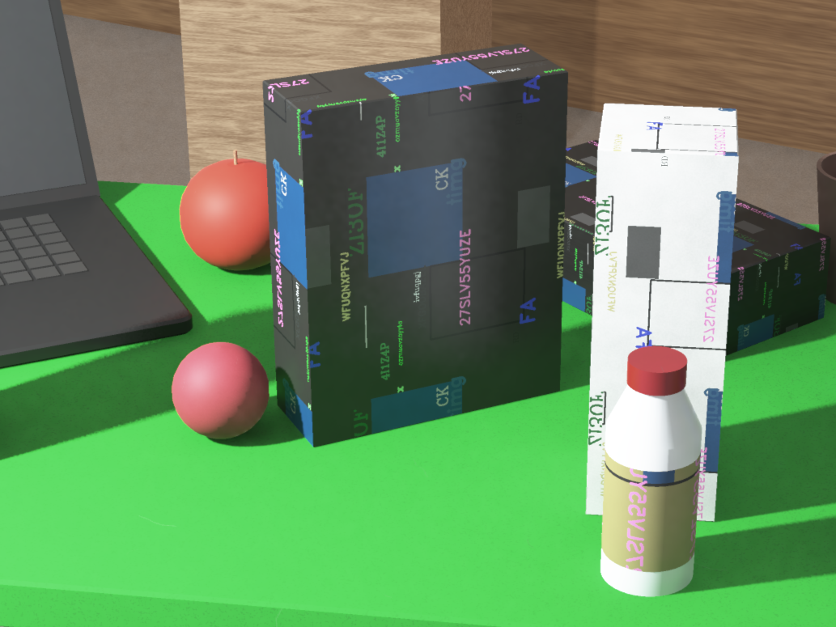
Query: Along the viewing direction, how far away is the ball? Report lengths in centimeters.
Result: 113.2cm
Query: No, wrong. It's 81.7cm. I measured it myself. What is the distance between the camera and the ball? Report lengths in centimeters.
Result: 81.7cm
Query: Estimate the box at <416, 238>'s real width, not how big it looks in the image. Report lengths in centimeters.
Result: 12.6cm
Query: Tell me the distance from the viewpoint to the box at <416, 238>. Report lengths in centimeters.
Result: 81.7cm
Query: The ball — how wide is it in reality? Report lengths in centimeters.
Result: 4cm
